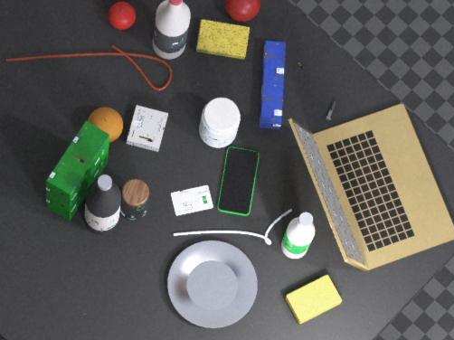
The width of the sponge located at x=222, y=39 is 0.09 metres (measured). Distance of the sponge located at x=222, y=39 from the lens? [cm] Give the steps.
Real span = 9.0 cm, as given
Endpoints: (220, 55), (225, 23)
Span in pixels = sqrt((225 - 220)**2 + (55 - 23)**2) = 32 px
Focal length ~ 2210 px
Depth = focal length * real span / span in pixels = 2210 * 9.0 / 32 = 621.6 cm
